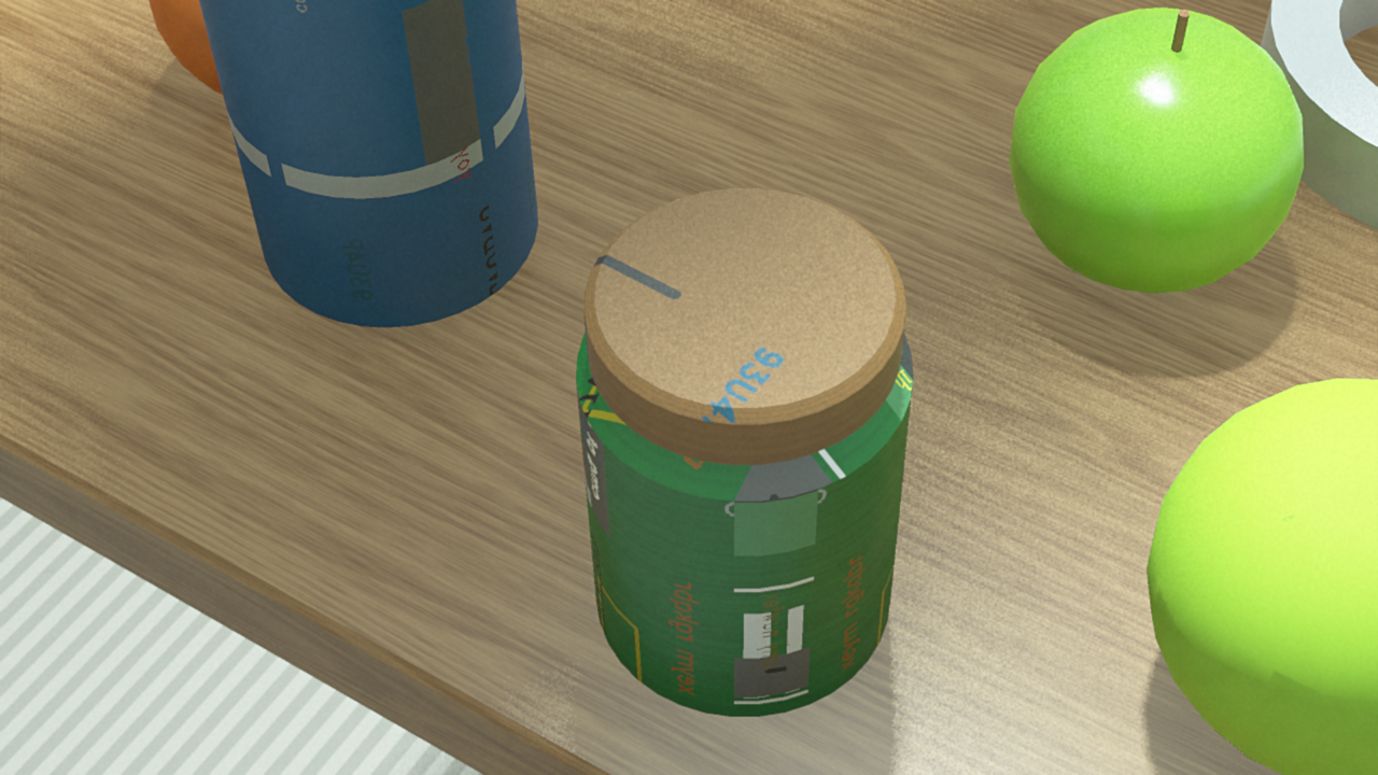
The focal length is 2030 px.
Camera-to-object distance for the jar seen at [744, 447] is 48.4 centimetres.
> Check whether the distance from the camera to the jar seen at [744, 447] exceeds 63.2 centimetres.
no
